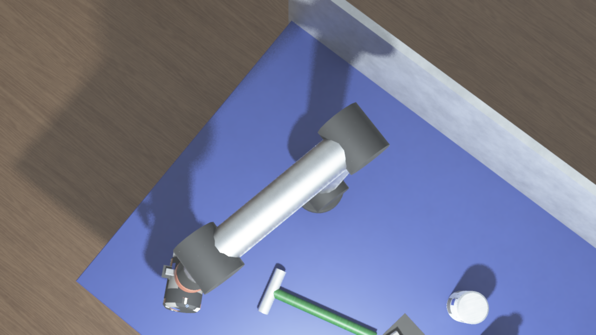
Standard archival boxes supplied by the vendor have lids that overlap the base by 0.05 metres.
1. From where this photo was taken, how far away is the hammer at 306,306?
1.66 metres
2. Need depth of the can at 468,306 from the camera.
1.58 metres
